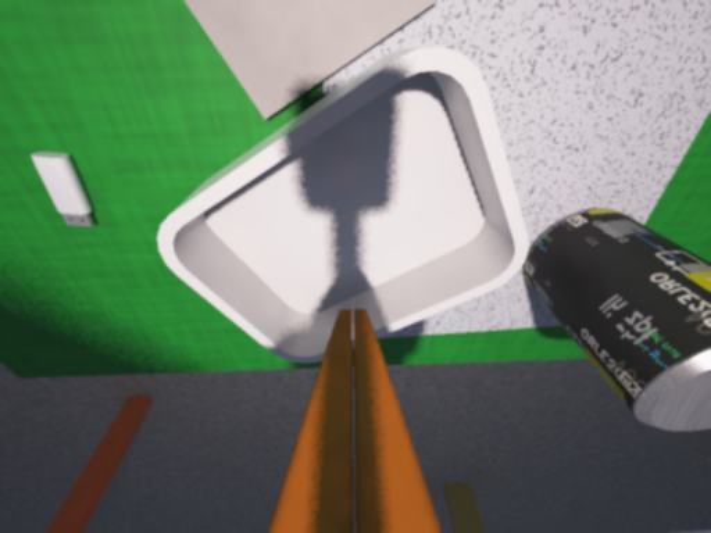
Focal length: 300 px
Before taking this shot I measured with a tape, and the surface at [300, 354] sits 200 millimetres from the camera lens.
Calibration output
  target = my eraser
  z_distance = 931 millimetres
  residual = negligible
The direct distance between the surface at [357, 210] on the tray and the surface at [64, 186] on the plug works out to 162 millimetres.
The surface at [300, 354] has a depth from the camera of 200 millimetres.
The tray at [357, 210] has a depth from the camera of 182 millimetres.
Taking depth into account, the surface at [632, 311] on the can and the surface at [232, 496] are 2851 millimetres apart.
